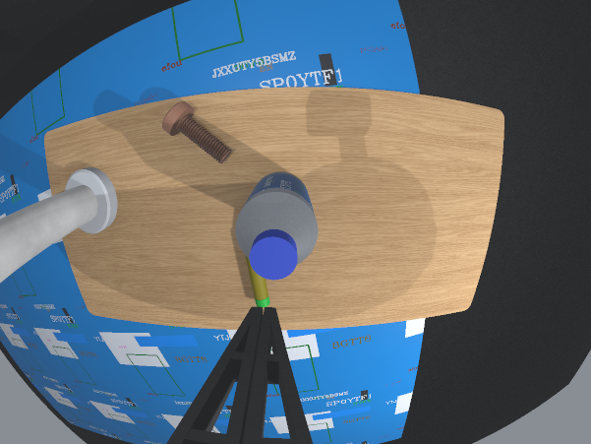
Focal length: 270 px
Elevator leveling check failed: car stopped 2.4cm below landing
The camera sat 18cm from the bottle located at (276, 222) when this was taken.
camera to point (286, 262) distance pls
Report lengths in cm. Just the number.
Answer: 16.6
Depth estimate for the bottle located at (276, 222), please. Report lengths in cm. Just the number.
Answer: 18
